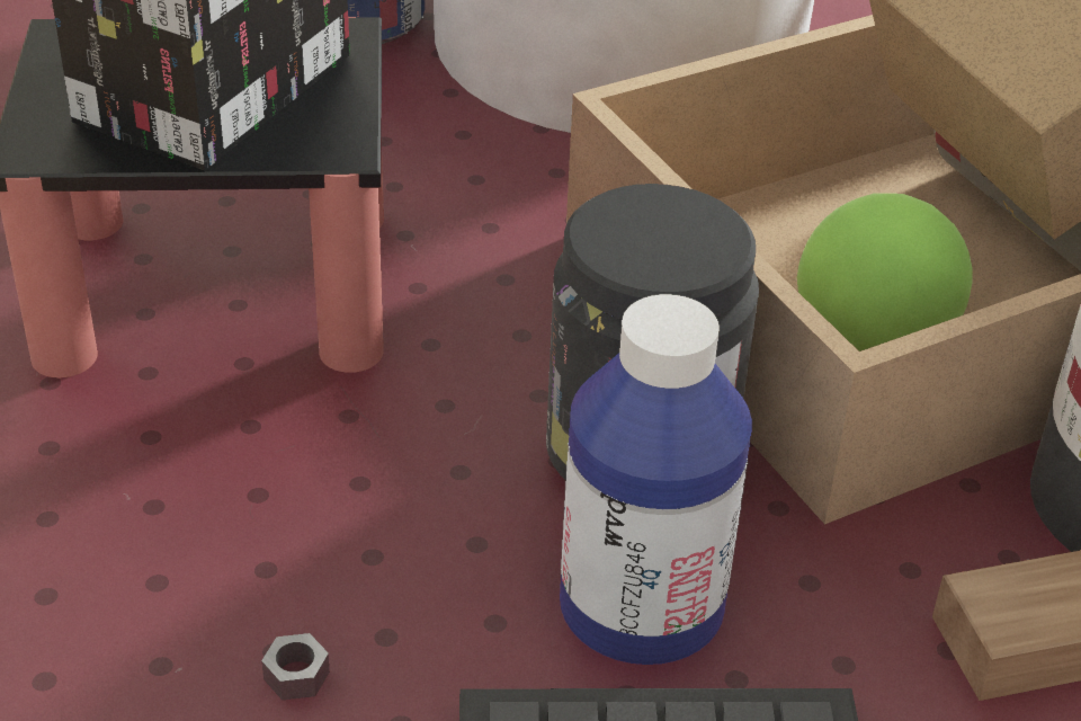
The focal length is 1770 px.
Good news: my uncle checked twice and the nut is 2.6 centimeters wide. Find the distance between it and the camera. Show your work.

Actual size: about 2.6 cm (given)
Edge pixels: (262, 670), (328, 662)
Apparent size = sqrt((328 - 262)^2 + (670 - 662)^2) = 66 px
Depth = focal length * actual size / apparent size = 1770 * 2.6 / 66 = 69.7 cm
